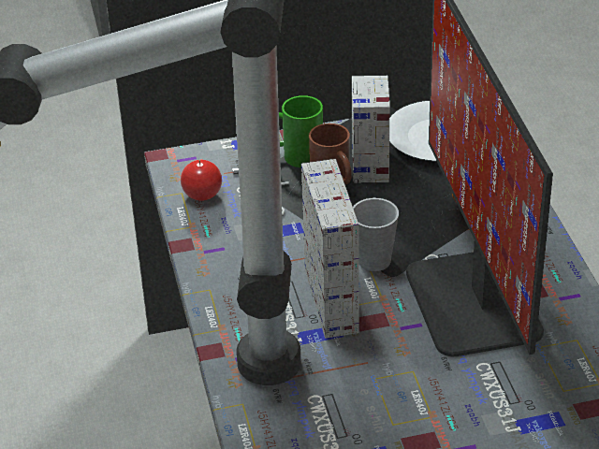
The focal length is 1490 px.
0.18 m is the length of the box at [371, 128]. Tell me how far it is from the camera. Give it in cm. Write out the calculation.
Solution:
Real size = 18.0 cm (from the question)
Edges: (371, 76), (371, 181)
Size in pixels = 181 − 76 = 105 px
Depth = focal length × real size ÷ size in pixels = 1490 × 18.0 ÷ 105 = 255.4 cm
